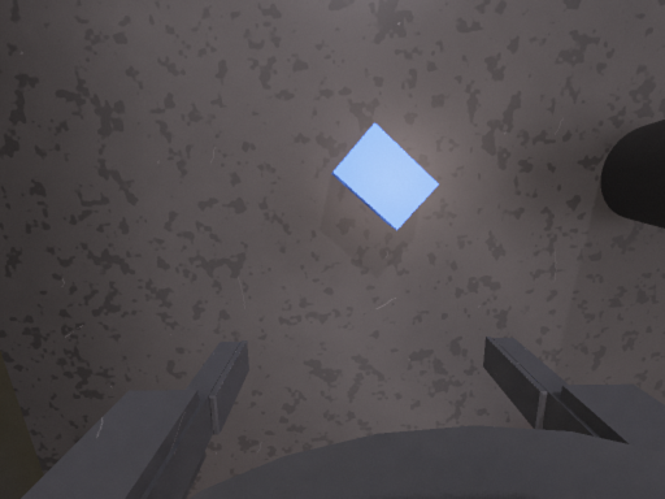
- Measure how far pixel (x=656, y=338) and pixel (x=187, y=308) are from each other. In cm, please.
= 35.6
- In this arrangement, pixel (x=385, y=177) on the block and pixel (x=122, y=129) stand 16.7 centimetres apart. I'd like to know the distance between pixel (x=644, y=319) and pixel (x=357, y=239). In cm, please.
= 22.8
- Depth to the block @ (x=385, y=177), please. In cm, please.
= 17.6
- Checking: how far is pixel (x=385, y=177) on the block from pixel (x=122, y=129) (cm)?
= 16.7
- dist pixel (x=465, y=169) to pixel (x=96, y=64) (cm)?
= 23.9
